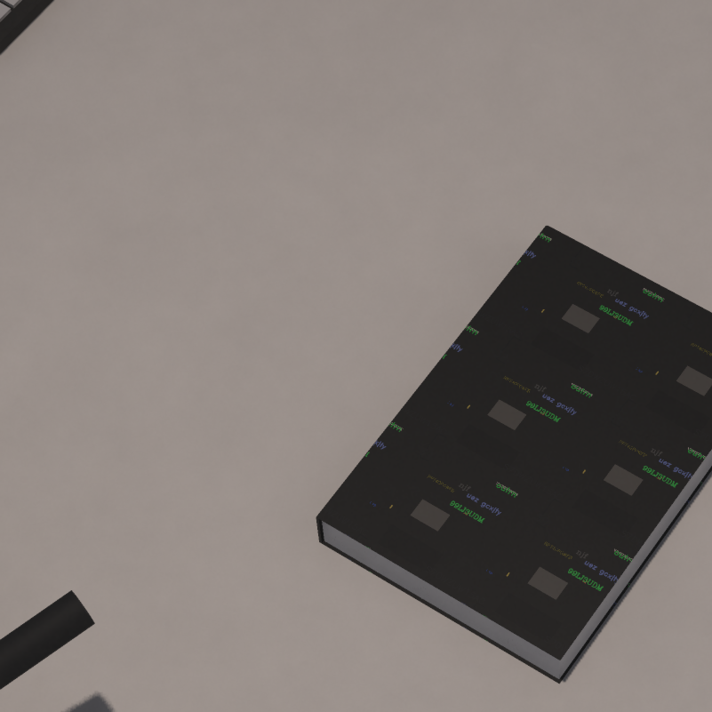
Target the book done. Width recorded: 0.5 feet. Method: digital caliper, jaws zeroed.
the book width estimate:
0.5 feet.
